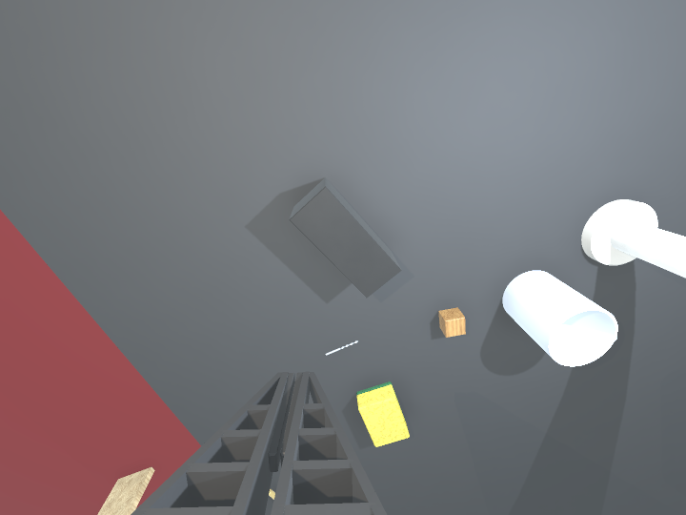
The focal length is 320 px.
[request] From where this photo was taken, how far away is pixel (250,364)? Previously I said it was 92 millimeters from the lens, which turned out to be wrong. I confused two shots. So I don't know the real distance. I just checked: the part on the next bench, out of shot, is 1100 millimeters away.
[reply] Approx. 501 millimeters.
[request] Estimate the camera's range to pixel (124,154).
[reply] Approx. 379 millimeters.
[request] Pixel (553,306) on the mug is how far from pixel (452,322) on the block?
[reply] Approx. 124 millimeters.
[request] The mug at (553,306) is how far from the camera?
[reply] Approx. 393 millimeters.
